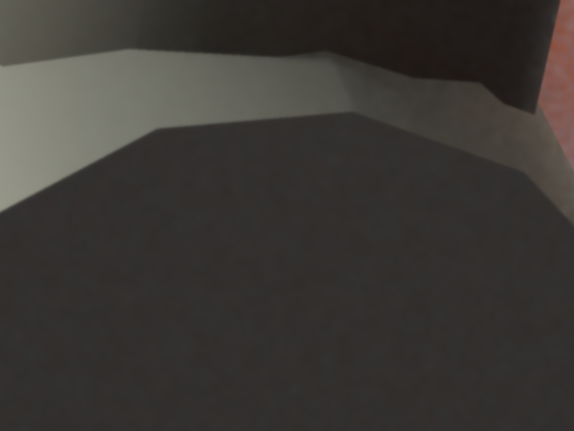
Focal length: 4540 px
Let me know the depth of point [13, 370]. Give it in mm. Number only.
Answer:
373
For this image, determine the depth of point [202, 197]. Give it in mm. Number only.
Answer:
369
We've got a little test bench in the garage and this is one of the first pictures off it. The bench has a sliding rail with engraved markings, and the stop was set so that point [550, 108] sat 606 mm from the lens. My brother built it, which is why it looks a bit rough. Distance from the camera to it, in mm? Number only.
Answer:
606
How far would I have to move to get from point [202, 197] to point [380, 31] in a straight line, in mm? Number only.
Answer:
22
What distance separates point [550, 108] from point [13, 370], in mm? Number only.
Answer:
242
